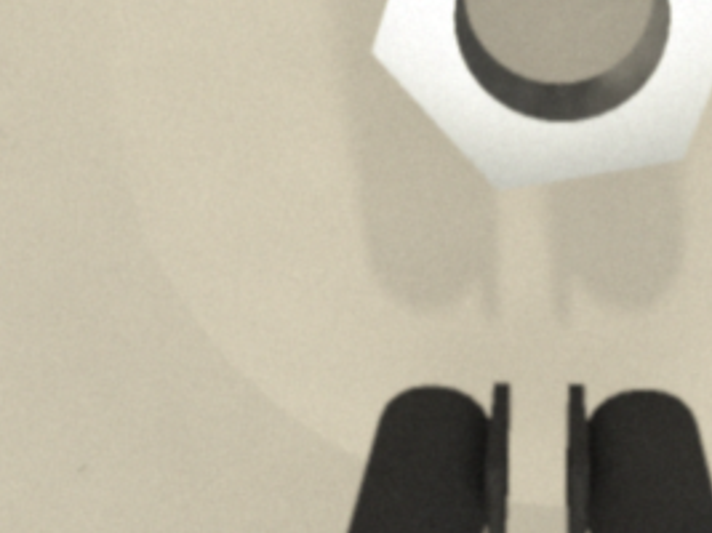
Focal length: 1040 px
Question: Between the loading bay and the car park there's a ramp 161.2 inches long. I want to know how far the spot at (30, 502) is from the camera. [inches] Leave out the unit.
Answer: 5.2

